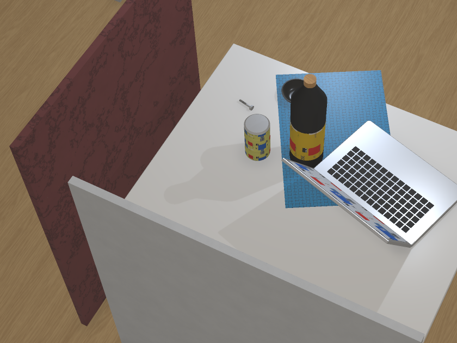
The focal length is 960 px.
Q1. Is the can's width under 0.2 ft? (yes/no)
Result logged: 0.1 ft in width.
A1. yes

